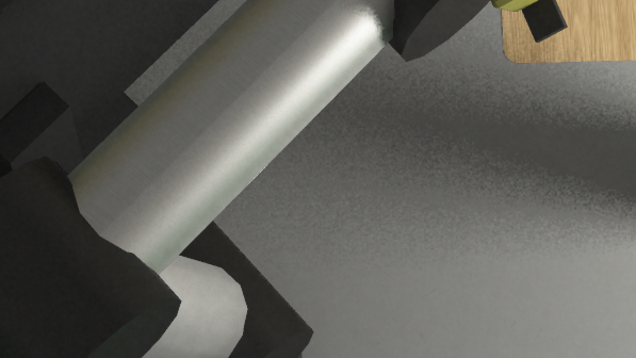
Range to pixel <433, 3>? 1.77 metres
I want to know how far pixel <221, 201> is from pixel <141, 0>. 0.35 metres
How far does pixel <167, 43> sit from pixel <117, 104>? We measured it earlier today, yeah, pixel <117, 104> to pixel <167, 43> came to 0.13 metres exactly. 0.13 metres
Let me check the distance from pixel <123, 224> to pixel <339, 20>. 0.19 metres
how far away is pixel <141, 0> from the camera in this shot 2.12 metres
